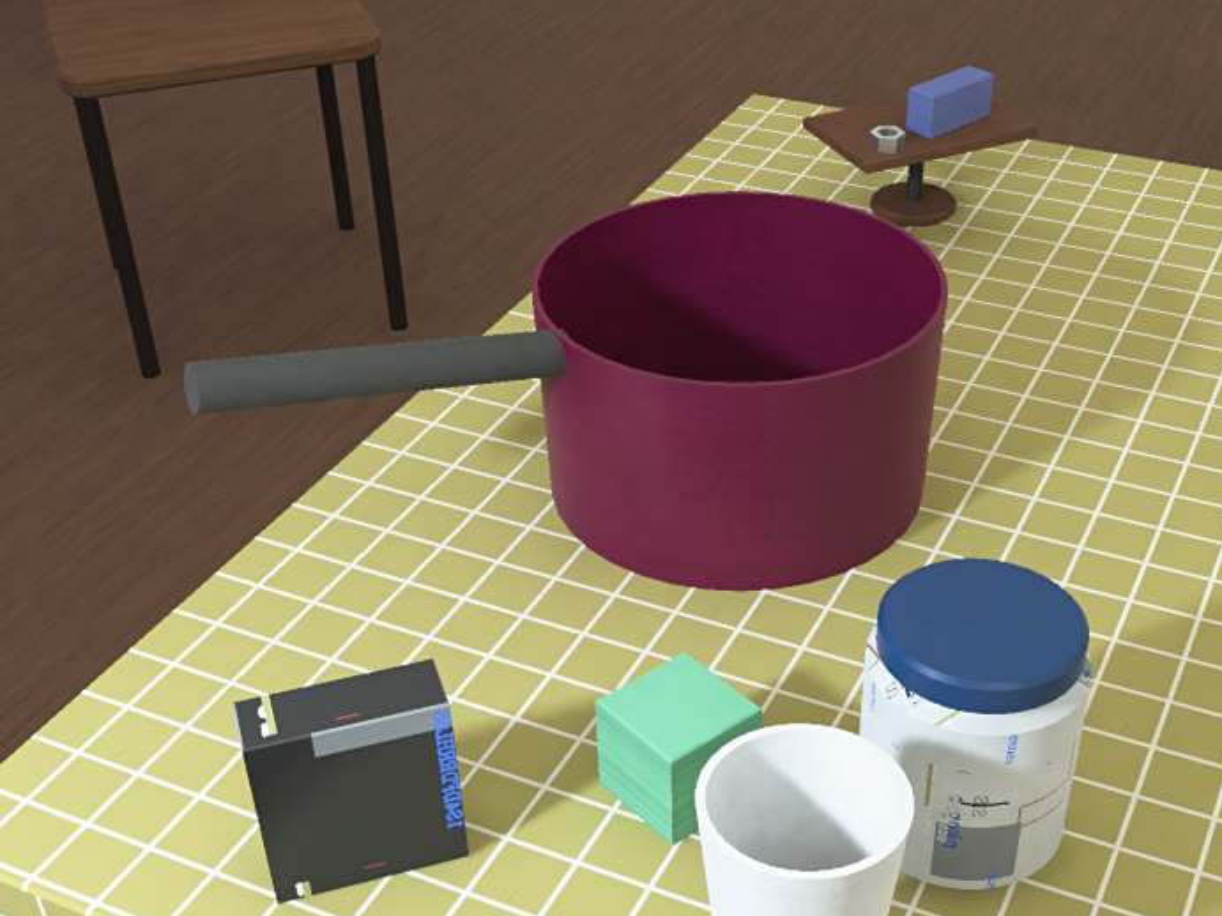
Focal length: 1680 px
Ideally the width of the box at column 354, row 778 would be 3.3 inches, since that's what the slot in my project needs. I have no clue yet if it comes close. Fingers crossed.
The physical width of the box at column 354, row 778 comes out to 2.9 inches.
